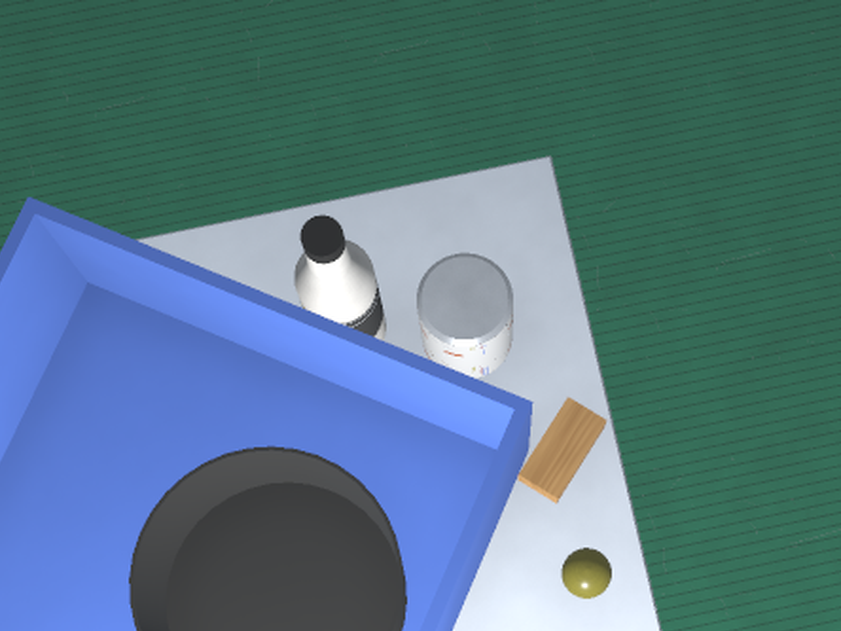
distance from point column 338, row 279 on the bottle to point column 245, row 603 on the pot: 0.29 m
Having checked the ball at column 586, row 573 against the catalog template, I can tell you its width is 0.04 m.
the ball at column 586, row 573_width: 0.04 m
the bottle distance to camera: 1.3 m
